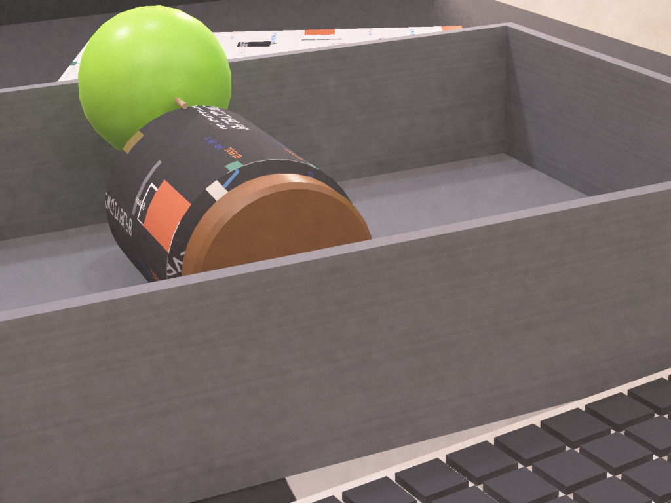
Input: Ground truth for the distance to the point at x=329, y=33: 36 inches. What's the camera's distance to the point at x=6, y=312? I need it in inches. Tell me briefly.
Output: The camera is separated from the point at x=6, y=312 by 13 inches.
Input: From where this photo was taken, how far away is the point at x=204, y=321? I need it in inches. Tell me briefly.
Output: Seen from the camera, the point at x=204, y=321 lies at a depth of 13.8 inches.
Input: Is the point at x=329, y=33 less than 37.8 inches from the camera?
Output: yep
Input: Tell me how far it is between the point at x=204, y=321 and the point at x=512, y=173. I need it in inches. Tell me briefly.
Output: The straight-line distance between the point at x=204, y=321 and the point at x=512, y=173 is 11.7 inches.
